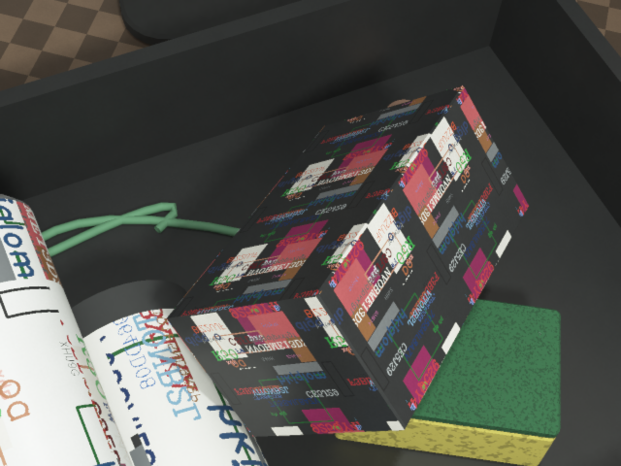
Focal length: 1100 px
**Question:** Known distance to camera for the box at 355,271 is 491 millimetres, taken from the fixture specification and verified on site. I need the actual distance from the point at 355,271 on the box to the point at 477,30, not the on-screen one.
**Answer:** 364 millimetres

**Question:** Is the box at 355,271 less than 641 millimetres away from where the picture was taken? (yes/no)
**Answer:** yes

